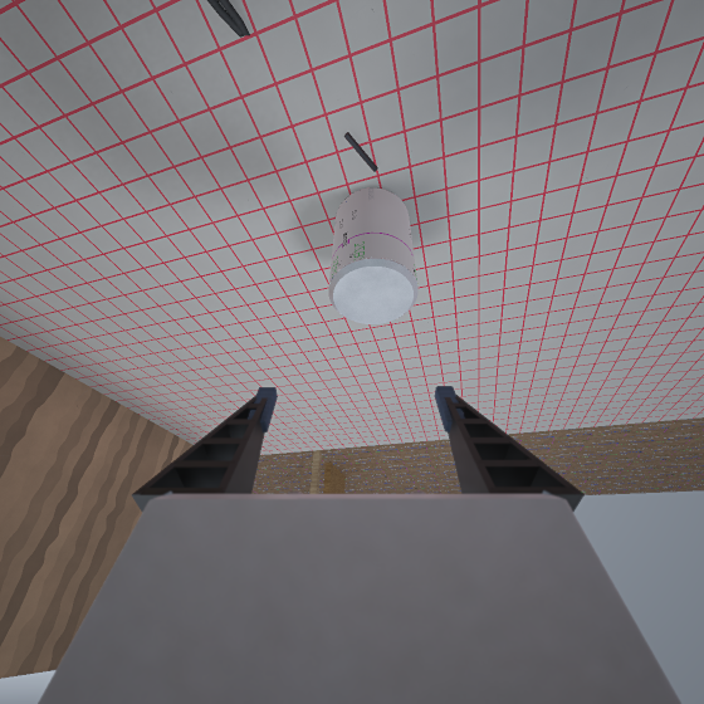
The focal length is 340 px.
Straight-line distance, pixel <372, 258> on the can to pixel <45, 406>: 62.7 cm.
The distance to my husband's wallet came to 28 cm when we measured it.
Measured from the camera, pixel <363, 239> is 26.6 cm away.
